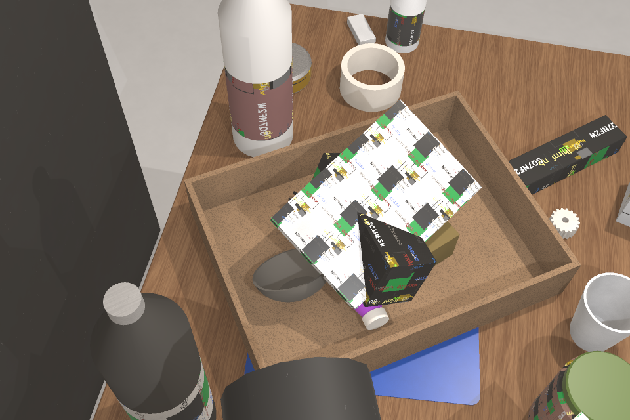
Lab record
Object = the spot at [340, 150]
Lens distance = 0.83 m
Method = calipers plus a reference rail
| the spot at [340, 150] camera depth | 0.83 m |
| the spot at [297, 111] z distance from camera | 0.9 m |
